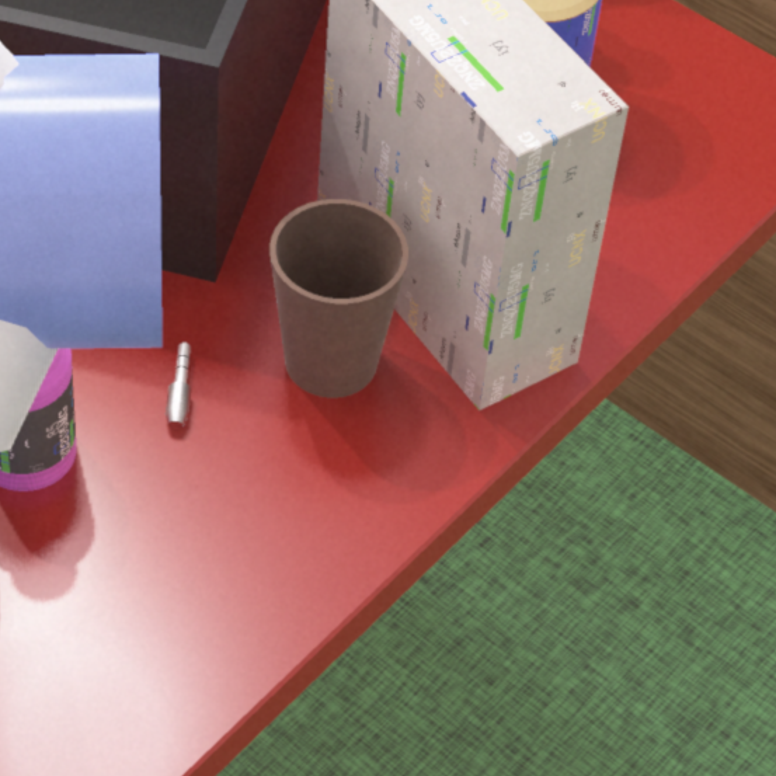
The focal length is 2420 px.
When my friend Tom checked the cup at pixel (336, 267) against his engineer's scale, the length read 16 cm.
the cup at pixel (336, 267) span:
16 cm
